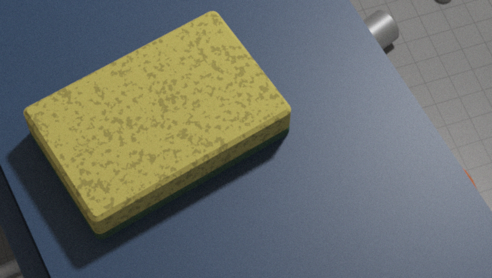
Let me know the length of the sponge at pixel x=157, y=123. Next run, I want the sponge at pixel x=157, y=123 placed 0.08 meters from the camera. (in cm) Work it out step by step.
Distance from the camera ≈ 54.9 cm
Opposite edges: (57, 177), (256, 63)
Size in pixels = √((256 − 57)² + (177 − 63)²) = 229 px
Focal length ≈ 1100 px
Physical size = distance from the camera × size in pixels ÷ focal length = 54.9 × 229 ÷ 1100 = 11.4 cm
